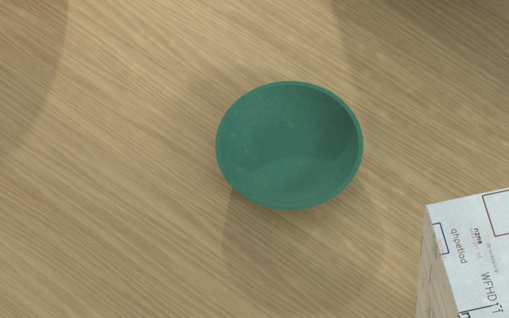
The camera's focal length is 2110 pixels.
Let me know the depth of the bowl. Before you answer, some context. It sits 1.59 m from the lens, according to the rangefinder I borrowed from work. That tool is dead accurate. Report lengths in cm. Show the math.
Distance from the camera ~ 159.0 cm (your figure)
Answer: 159.0 cm
